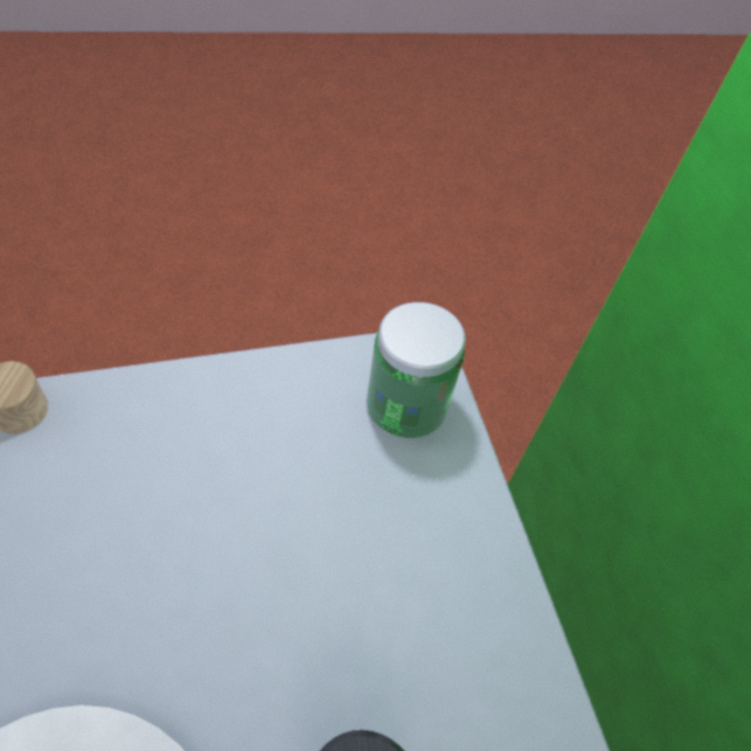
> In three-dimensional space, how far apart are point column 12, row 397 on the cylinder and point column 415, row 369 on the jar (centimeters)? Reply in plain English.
Just about 36.2 centimetres.
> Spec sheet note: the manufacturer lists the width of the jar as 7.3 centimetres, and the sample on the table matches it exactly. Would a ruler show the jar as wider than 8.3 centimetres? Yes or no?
No.
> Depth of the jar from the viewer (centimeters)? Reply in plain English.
That's 55.4 centimetres.
